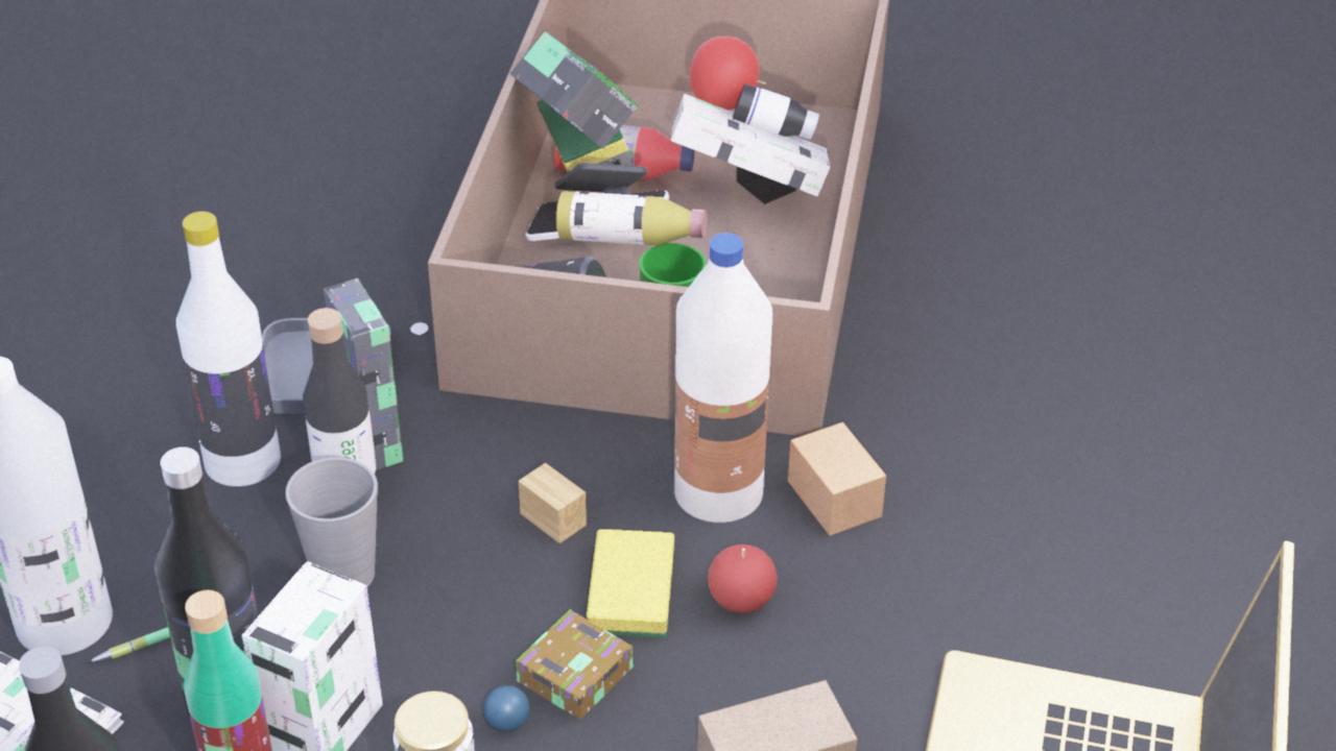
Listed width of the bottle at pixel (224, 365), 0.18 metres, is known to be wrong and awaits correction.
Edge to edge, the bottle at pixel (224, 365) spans 0.07 metres.
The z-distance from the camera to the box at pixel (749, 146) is 2.29 metres.
